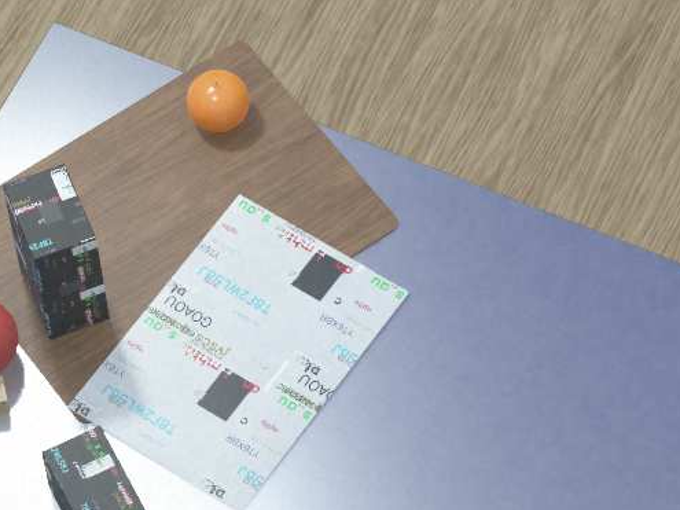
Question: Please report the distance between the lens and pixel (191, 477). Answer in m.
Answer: 3.51

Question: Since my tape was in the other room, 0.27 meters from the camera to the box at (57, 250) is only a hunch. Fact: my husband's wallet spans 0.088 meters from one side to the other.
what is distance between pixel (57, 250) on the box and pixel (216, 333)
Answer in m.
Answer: 0.22

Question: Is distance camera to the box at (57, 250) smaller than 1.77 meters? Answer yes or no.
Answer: No.

